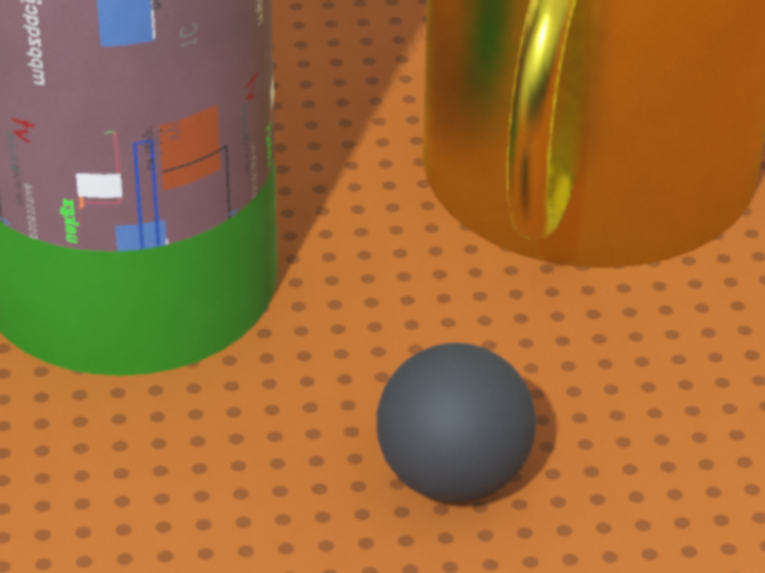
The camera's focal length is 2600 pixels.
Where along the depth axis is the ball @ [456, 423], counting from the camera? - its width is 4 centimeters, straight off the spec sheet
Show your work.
Physical size = 4.0 cm (your figure)
Endpoints: (376, 422), (535, 422)
Apparent size = 535 - 376 = 159 px
Distance from the camera = focal length · physical size / apparent size = 2600 · 4.0 / 159 = 65.4 cm
